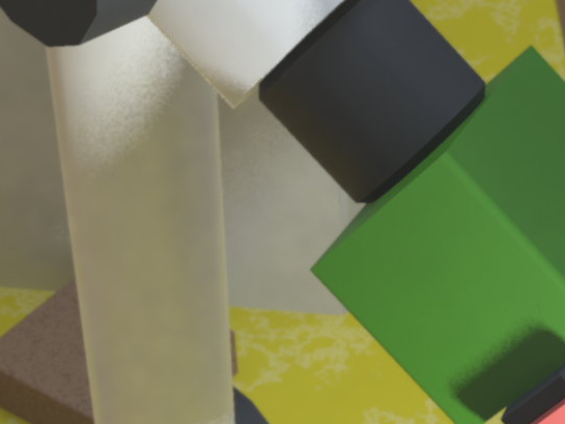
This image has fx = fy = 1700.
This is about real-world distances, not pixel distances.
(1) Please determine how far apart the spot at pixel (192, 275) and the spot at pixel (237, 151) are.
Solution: 0.324 meters
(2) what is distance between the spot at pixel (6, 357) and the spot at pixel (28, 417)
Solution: 0.038 meters
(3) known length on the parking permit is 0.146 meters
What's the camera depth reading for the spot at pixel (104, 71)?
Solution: 0.634 meters
